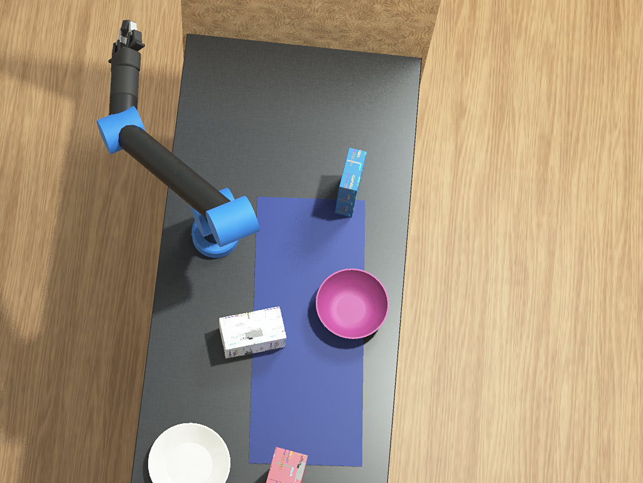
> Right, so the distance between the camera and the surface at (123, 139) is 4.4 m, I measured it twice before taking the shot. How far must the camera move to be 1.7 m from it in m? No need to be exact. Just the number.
2.7
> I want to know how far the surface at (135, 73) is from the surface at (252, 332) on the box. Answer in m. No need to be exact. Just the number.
0.7
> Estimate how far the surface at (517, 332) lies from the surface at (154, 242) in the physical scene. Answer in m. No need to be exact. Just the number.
1
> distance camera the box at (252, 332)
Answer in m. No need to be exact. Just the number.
4.4
